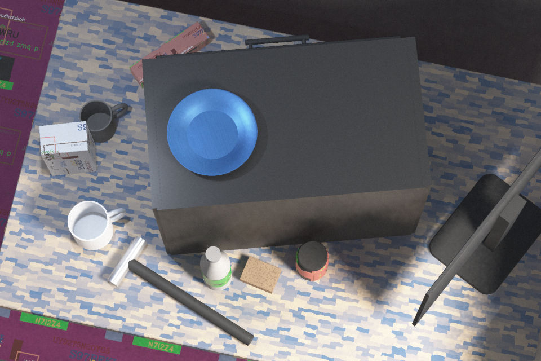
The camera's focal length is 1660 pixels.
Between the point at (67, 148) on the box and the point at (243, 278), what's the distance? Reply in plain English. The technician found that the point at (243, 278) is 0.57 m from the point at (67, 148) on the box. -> I get 0.57 m.
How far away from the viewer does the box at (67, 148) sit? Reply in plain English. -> 4.26 m from the camera.
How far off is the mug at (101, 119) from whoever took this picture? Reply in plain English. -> 4.49 m.
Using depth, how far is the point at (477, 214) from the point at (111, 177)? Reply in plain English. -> 0.98 m
